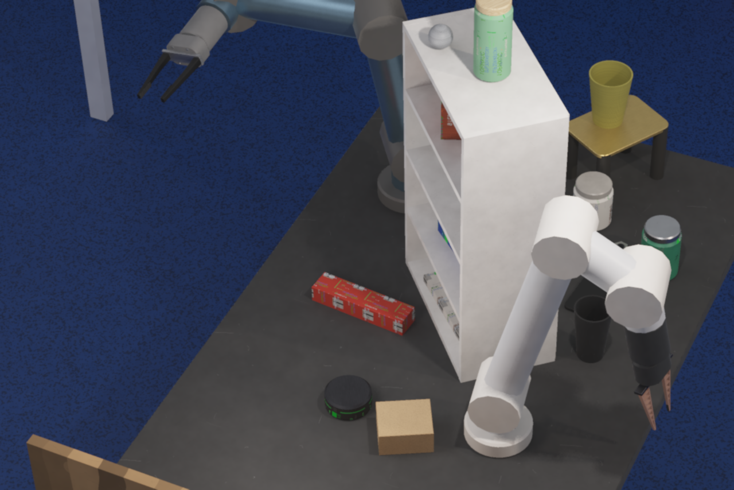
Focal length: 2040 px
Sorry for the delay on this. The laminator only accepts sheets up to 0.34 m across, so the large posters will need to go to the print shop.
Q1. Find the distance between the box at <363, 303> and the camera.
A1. I'd estimate 3.79 m.

